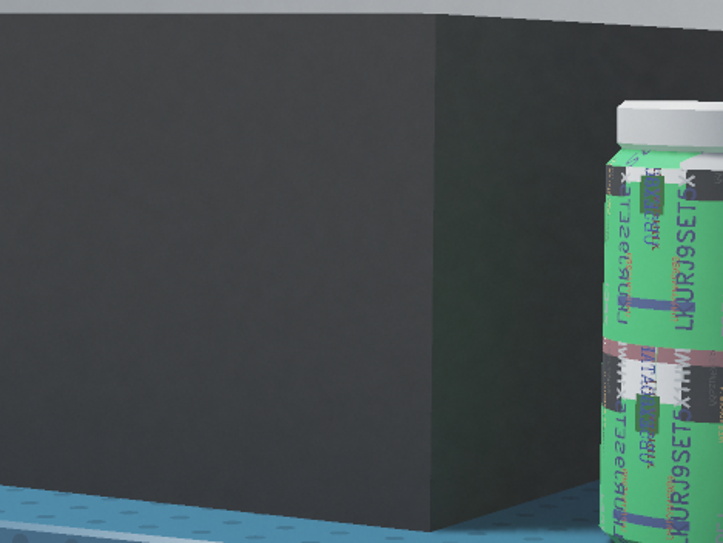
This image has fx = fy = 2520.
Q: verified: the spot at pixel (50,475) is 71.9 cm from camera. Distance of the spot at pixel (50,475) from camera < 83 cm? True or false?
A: True
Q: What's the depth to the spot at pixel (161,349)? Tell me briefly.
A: Depth: 69.7 cm.
